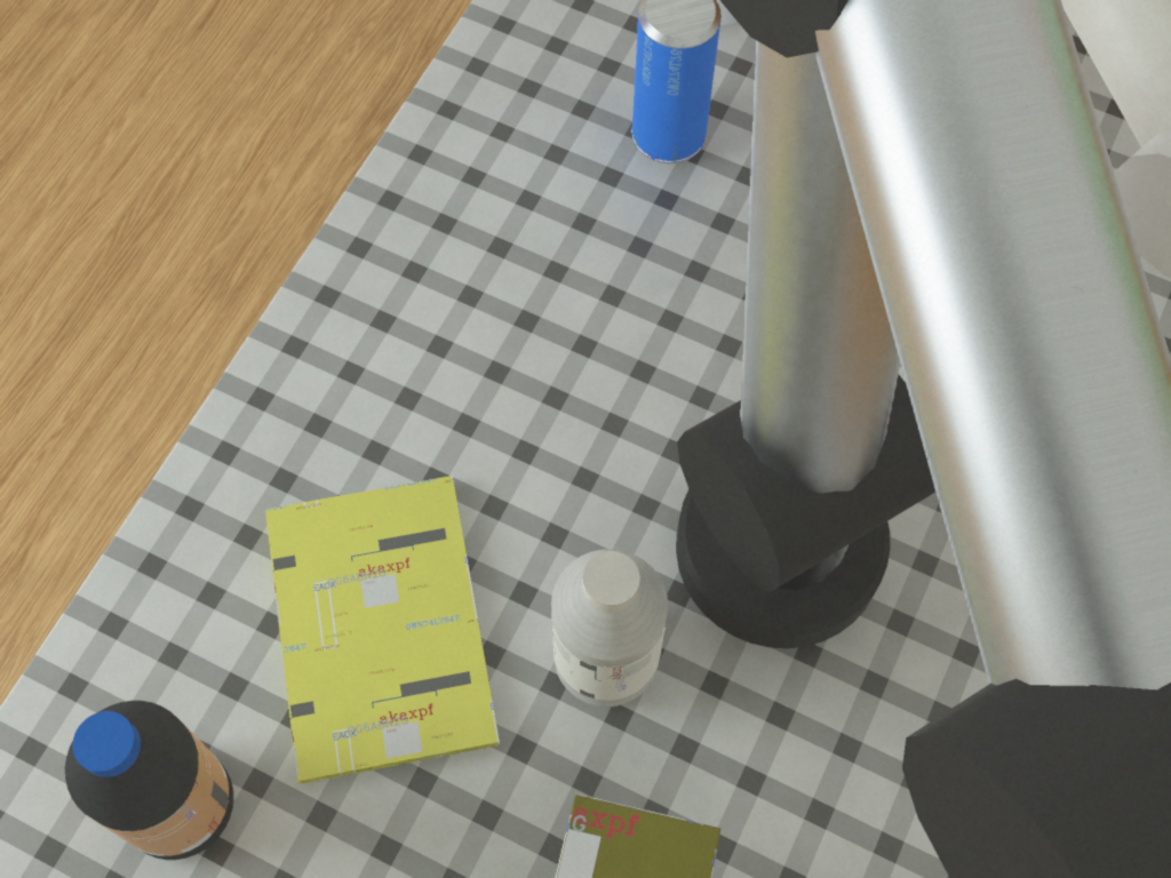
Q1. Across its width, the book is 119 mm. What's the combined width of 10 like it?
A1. 1190 mm

